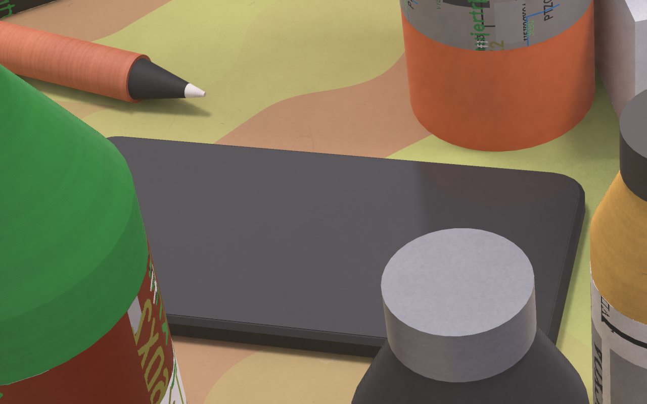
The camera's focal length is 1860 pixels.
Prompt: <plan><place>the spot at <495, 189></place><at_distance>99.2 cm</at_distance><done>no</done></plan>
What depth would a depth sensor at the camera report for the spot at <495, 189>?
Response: roughly 55.8 cm

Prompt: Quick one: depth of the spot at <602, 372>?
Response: roughly 46 cm

